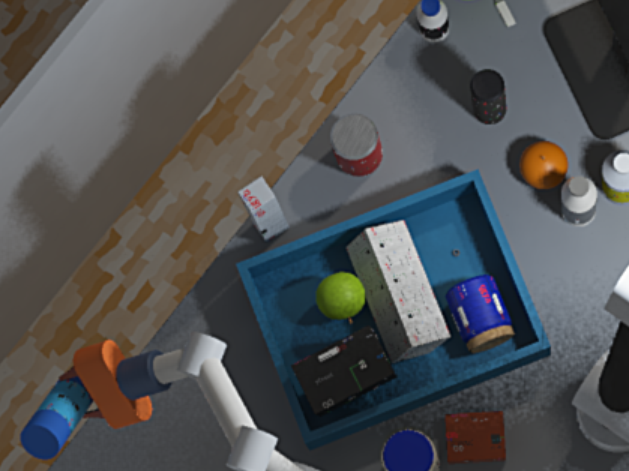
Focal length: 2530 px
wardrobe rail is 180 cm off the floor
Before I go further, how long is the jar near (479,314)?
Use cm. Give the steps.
Distance from the camera ≈ 385.1 cm
Opposite edges: (467, 281), (493, 346)
Size in pixels = √((493 − 467)² + (346 − 281)²) = 70 px
Physical size = distance from the camera × size in pixels / focal length = 385.1 × 70 / 2530 = 10.7 cm
